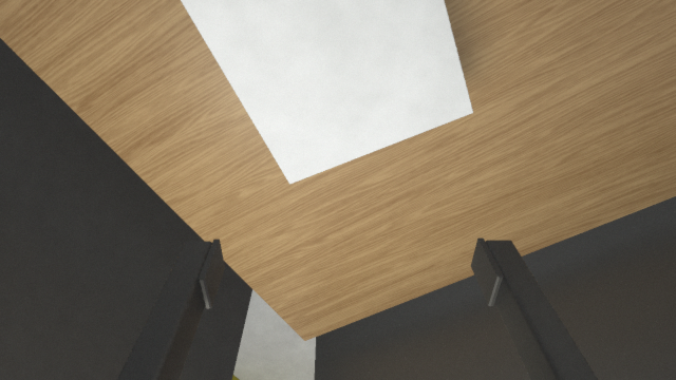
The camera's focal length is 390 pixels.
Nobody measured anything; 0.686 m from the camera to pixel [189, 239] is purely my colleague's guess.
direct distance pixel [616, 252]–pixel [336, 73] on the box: 0.539 m
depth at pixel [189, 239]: 0.853 m
